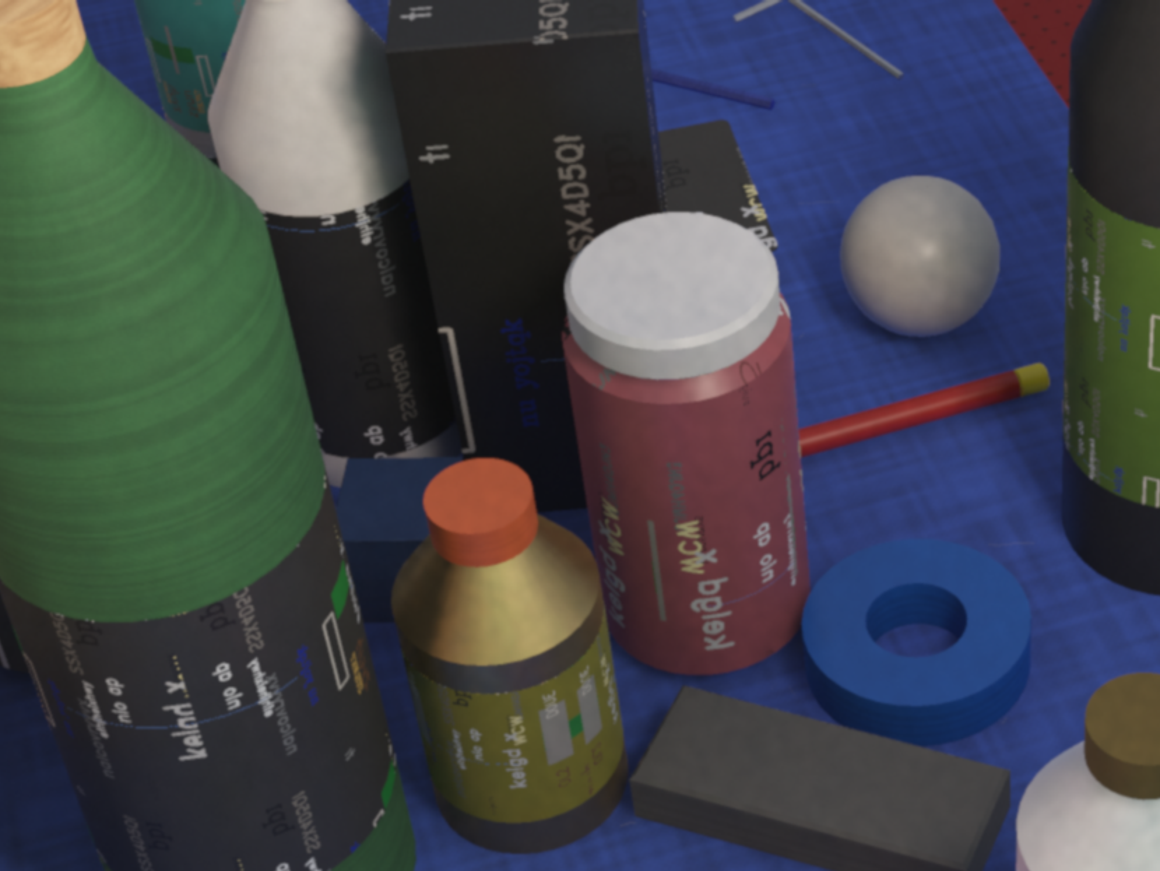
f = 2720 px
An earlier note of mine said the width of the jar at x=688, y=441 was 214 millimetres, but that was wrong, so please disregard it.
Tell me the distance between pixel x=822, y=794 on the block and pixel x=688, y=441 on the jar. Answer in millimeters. 112 millimetres
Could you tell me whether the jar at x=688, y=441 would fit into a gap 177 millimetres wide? yes
